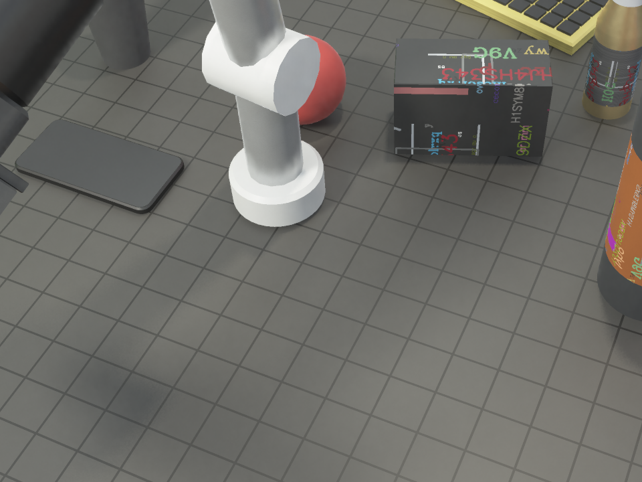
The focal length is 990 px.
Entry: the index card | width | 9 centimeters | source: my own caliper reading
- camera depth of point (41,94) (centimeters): 94.6
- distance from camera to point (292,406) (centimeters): 70.7
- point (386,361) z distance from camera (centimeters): 72.7
